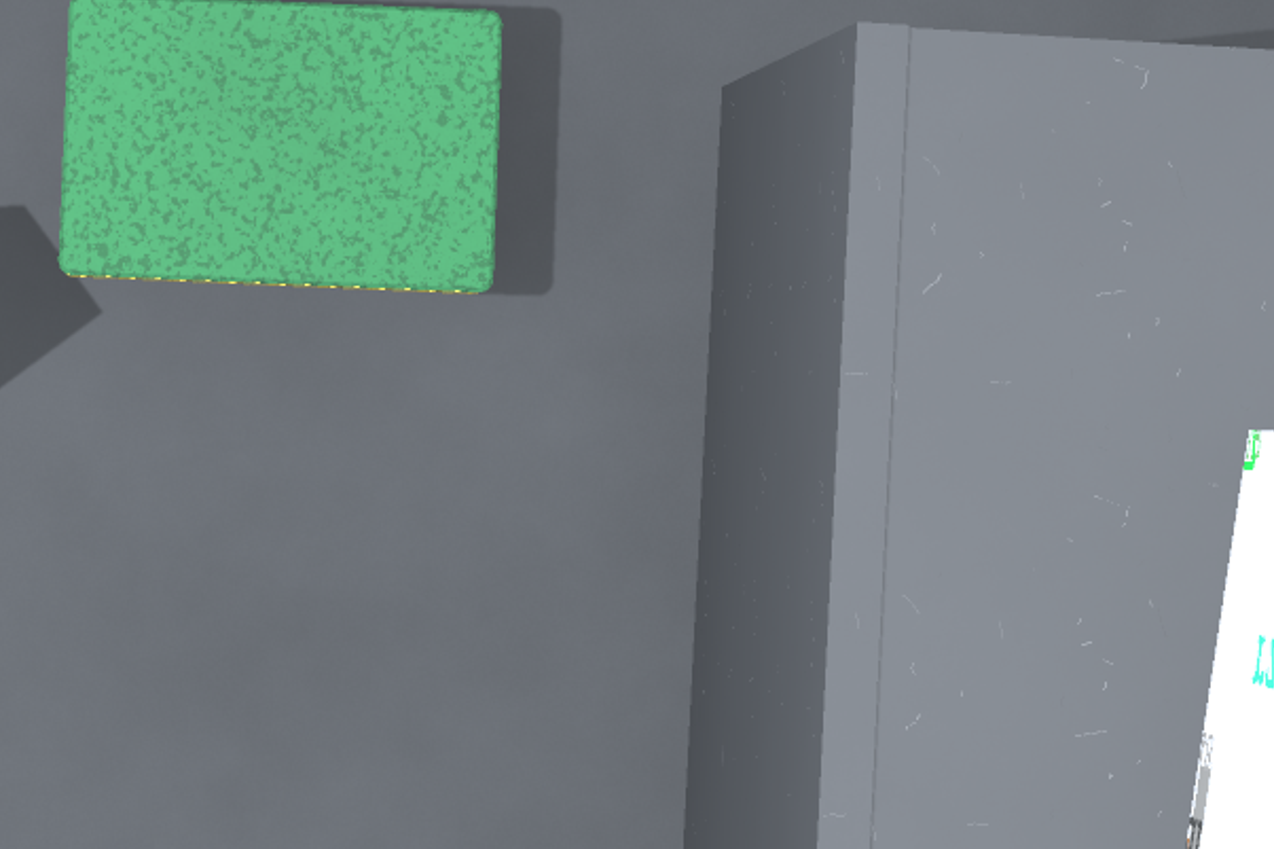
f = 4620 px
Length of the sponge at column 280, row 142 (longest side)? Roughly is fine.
11 centimeters
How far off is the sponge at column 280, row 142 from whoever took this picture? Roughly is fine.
114 centimeters
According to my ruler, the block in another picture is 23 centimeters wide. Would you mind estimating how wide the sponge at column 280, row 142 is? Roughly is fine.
7 centimeters
